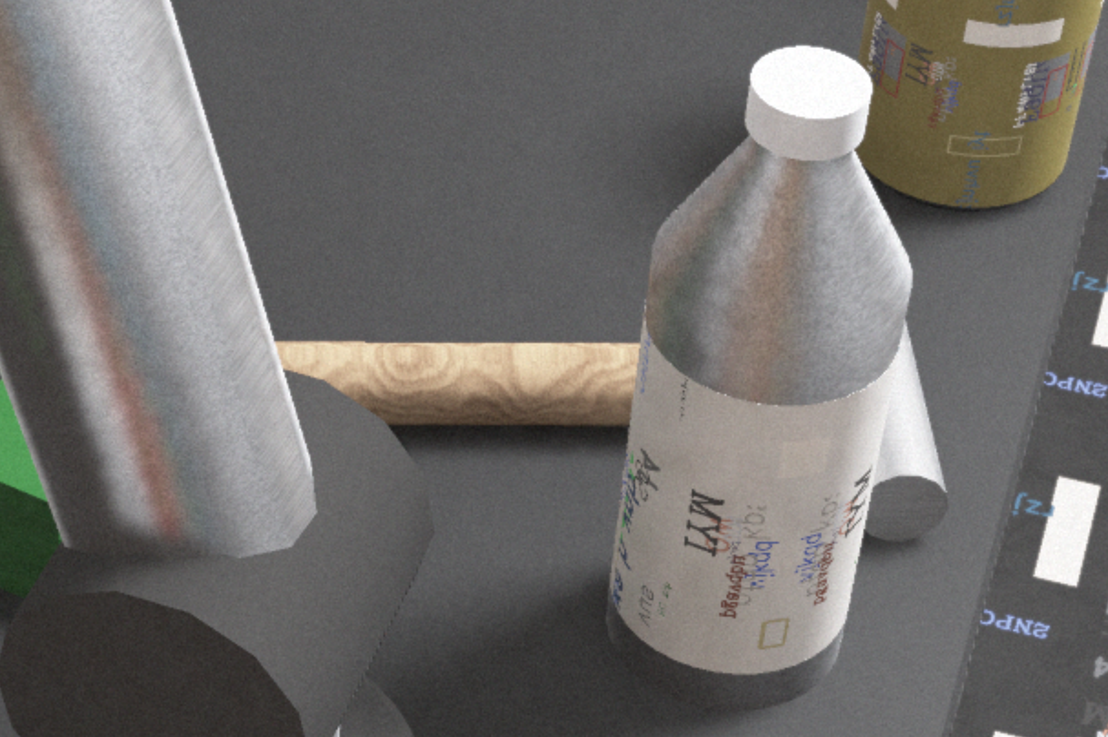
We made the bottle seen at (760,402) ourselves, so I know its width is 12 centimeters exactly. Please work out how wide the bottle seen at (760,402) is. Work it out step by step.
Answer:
Real size: about 12.0 cm (given)
So the width is 12.0 cm.
